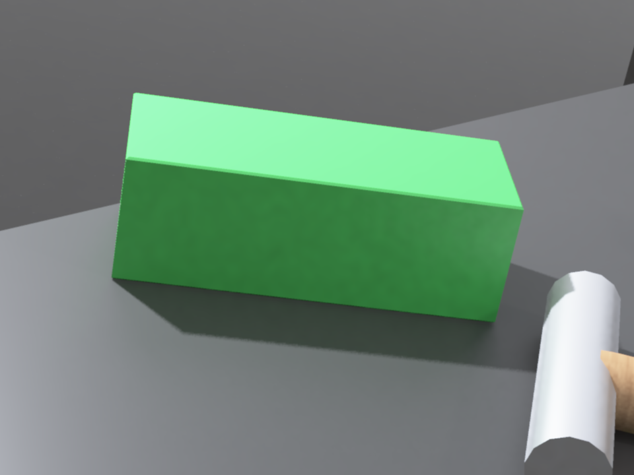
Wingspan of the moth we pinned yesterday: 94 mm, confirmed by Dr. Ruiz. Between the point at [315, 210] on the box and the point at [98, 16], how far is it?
Looks like 2297 mm.

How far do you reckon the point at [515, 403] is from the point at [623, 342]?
About 70 mm.

